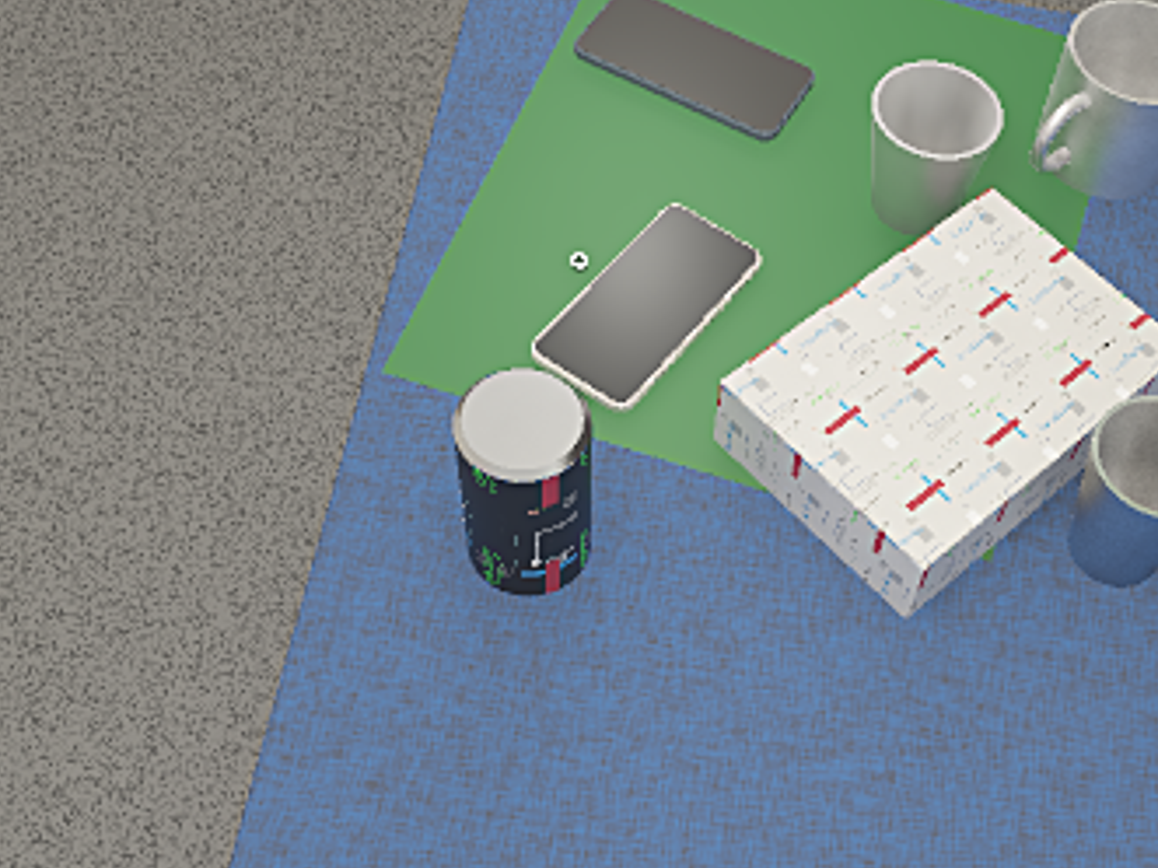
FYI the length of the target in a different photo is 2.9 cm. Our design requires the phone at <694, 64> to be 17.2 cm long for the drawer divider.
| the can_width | 6.2 cm |
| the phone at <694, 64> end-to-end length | 14.3 cm |
